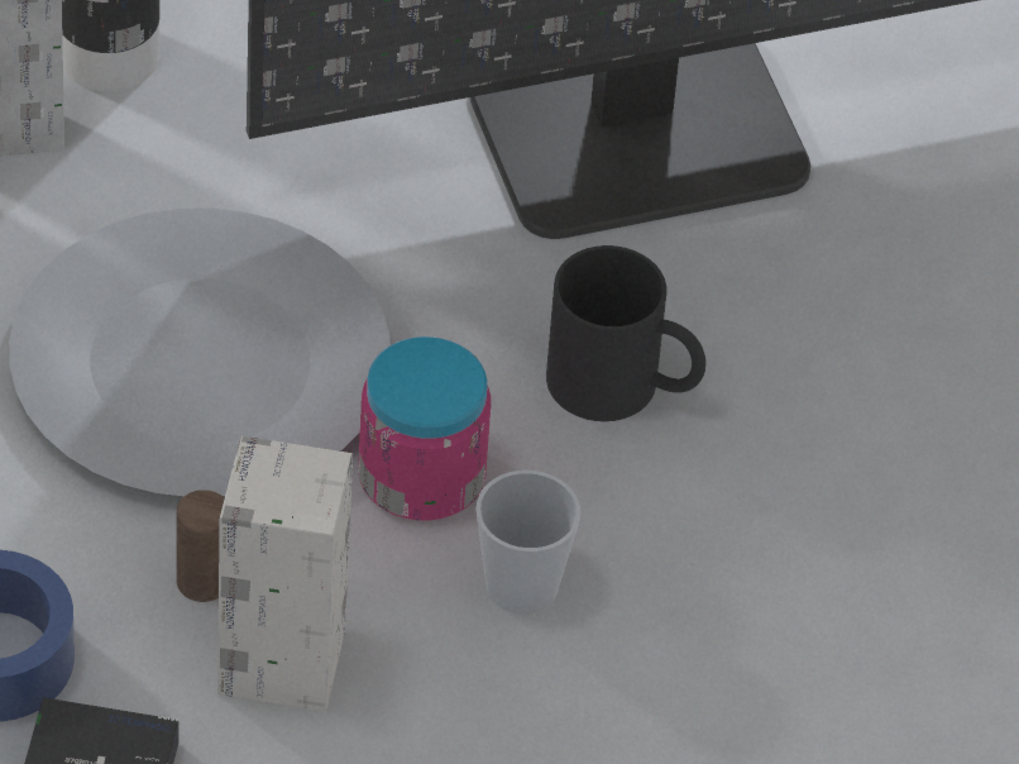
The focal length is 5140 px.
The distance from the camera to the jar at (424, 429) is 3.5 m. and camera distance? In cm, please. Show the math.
Distance from the camera ≈ 350.0 cm (as stated)
No estimate is needed, so the answer is 350.0 cm.
